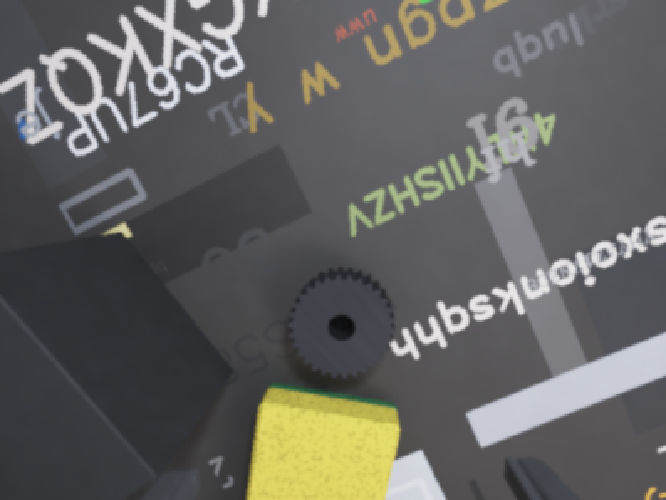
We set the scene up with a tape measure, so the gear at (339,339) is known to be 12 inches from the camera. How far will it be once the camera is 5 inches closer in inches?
7 inches
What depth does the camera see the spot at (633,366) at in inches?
12.8 inches
